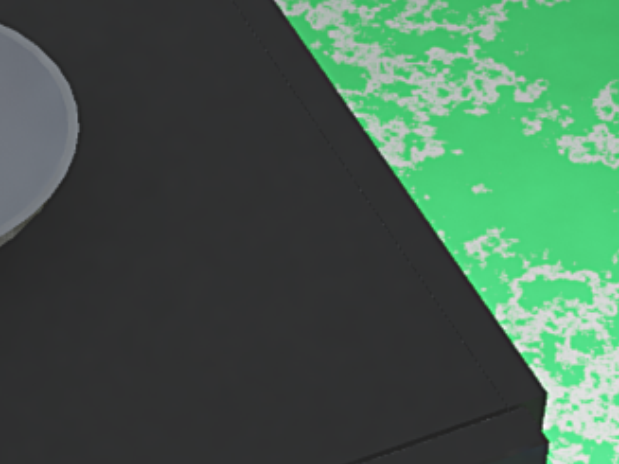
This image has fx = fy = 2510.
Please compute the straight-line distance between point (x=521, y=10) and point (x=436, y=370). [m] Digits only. 0.998
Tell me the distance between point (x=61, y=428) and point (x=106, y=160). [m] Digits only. 0.106
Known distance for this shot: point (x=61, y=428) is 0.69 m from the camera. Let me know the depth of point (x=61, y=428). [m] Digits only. 0.69
